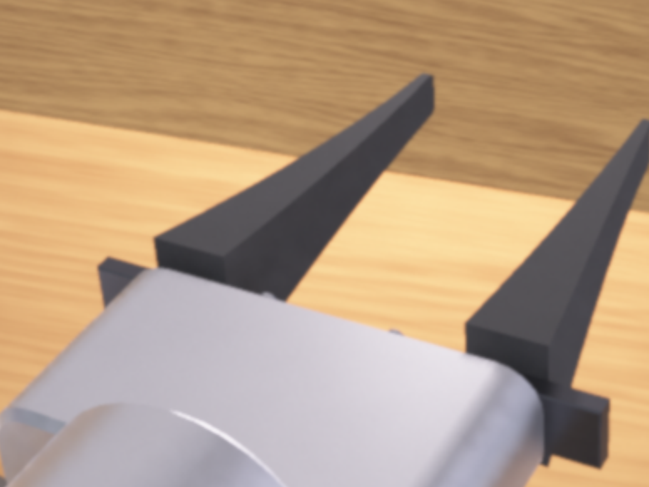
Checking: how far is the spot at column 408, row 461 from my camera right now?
The camera is 37.7 cm from the spot at column 408, row 461.
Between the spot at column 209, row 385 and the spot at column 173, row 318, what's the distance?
I'd say 2.7 cm.
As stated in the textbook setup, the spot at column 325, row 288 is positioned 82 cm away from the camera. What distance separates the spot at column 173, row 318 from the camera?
That's 42 cm.
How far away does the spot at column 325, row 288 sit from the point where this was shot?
82 cm from the camera.
